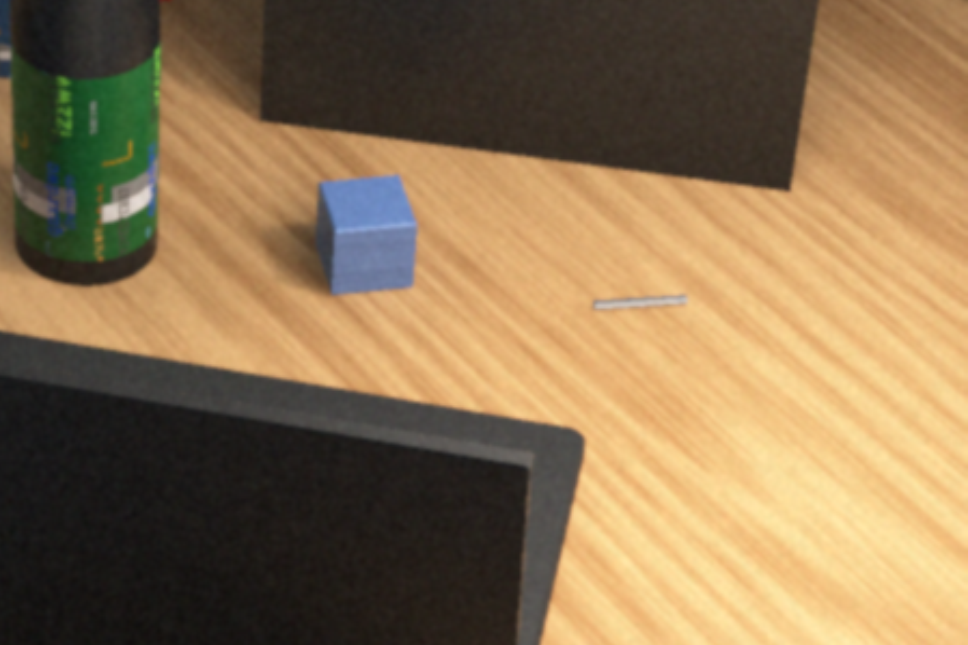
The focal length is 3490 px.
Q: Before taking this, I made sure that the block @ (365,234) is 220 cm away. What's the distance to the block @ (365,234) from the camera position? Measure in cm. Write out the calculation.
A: Distance from the camera = 220.0 cm (as stated)
Answer: 220.0 cm
